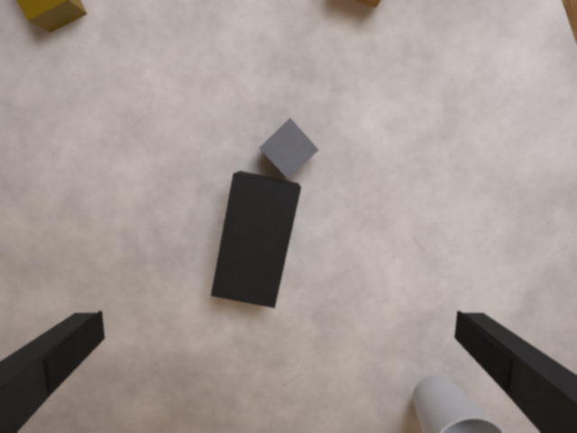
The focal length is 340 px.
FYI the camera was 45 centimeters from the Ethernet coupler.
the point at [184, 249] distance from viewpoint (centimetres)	36.4
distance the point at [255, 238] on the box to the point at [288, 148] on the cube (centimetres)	8.7
